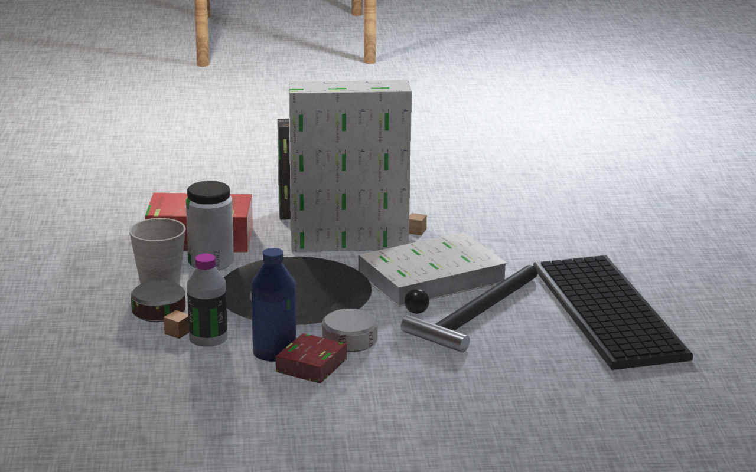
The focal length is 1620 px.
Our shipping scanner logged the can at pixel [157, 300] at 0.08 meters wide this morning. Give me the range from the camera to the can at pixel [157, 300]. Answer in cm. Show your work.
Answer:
Actual size ≈ 8.0 cm (given)
Endpoints: (131, 302), (185, 299)
Size in pixels = √((185 − 131)² + (302 − 299)²) = 54 px
Depth = focal length × actual size ÷ size in pixels = 1620 × 8.0 ÷ 54 = 240.0 cm
